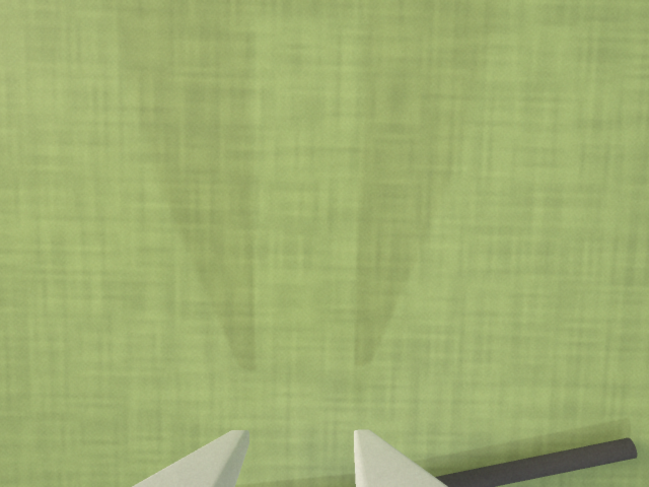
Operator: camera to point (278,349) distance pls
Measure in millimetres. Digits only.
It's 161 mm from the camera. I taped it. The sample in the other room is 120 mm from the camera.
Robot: 161
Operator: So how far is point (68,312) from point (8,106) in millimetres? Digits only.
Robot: 60
